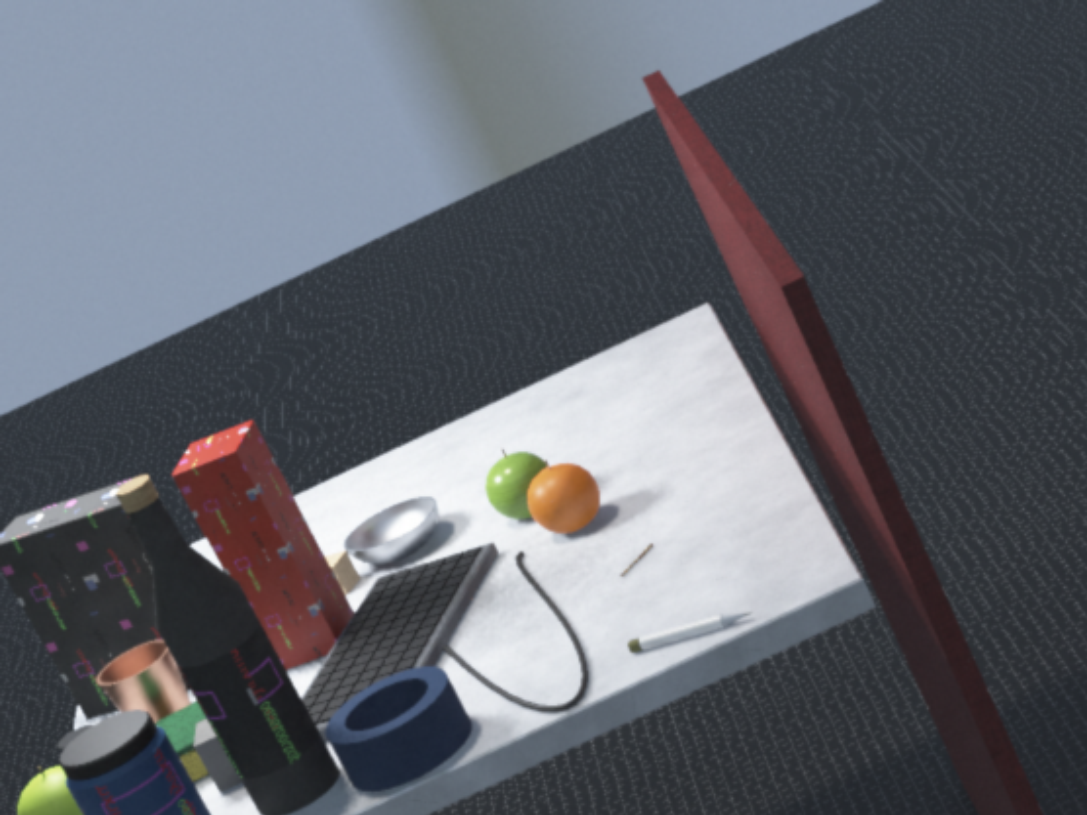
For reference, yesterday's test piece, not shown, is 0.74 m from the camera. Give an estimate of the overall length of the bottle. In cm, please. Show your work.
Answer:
Distance ≈ 234.4 cm
Edges: (131, 482), (306, 805)
Apparent span = sqrt((306 - 131)^2 + (805 - 482)^2) = 367 px
Focal length ≈ 2890 px
Physical span = distance * apparent span / focal length = 234.4 * 367 / 2890 = 29.8 cm
